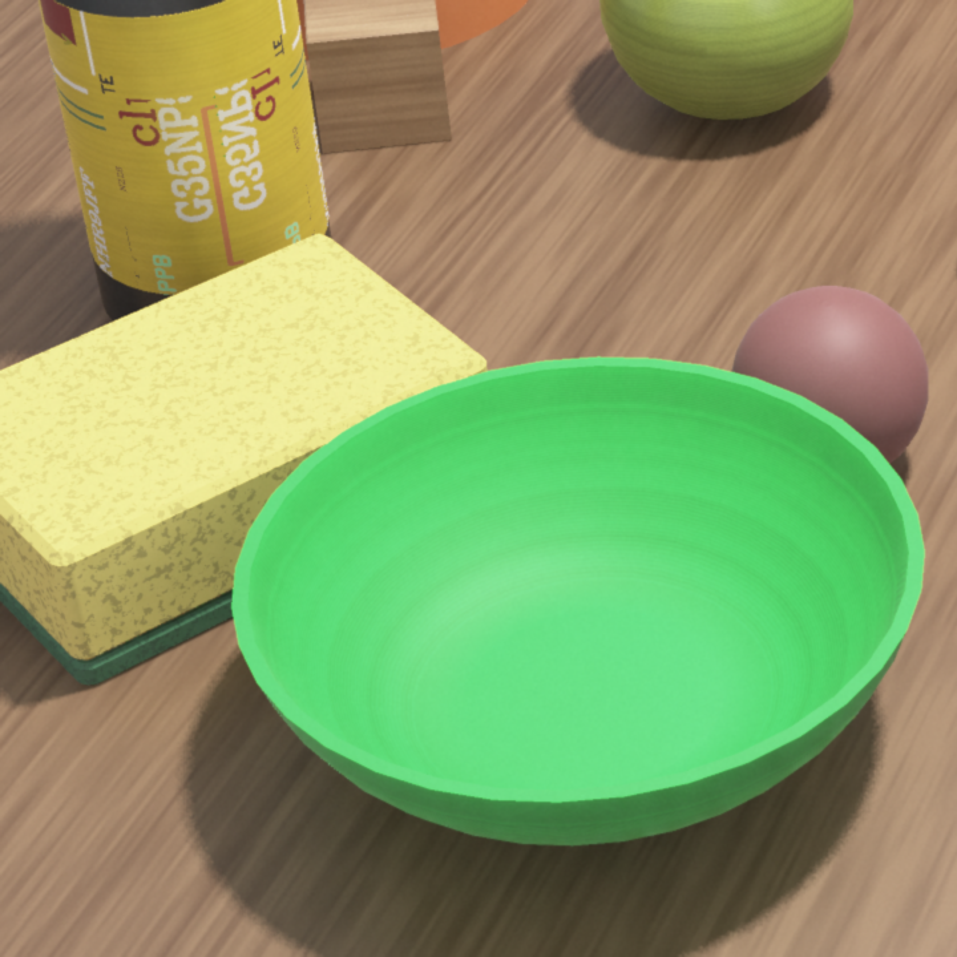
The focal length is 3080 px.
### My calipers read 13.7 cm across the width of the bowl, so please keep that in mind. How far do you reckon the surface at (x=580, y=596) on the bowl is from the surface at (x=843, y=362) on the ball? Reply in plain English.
It comes to 7.7 cm.

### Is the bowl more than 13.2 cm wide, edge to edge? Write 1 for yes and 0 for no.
1

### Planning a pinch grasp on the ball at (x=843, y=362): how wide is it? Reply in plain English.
4.2 cm

